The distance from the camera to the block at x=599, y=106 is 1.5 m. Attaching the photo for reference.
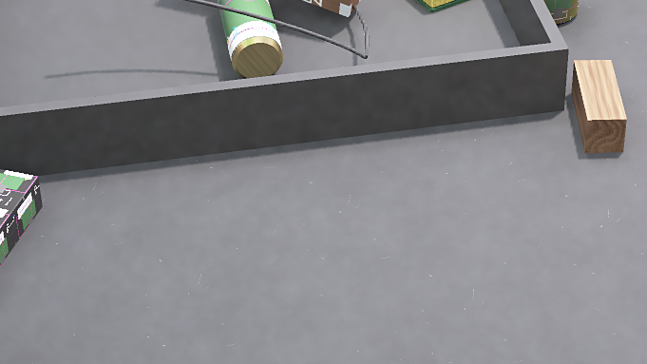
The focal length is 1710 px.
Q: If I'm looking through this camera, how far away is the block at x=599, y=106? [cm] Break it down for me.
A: Depth = 150.0 cm (given)
So the depth is 150.0 cm.
